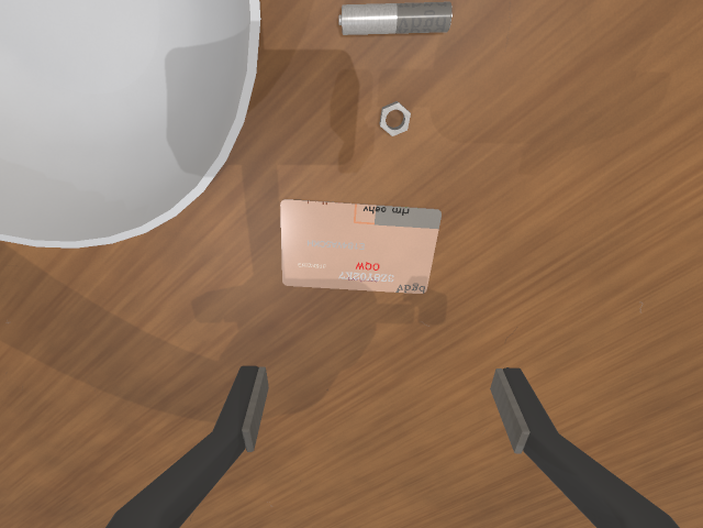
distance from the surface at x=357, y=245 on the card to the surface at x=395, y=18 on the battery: 10.8 centimetres
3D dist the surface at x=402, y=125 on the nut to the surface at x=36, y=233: 16.1 centimetres
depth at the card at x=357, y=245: 21.4 centimetres
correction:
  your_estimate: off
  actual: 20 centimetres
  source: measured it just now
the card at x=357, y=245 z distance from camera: 20 centimetres
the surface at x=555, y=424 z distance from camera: 26.9 centimetres
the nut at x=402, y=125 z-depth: 16.5 centimetres
